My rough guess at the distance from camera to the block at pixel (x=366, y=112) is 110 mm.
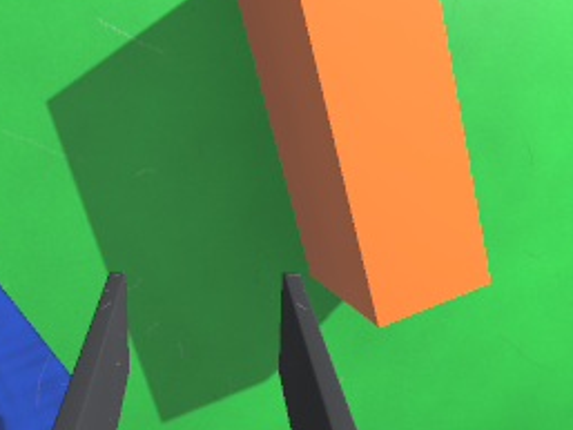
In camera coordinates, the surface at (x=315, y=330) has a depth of 110 mm.
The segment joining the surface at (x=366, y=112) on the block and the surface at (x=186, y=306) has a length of 73 mm.
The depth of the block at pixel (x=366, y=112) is 144 mm.
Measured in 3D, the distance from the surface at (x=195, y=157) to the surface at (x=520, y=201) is 99 mm.
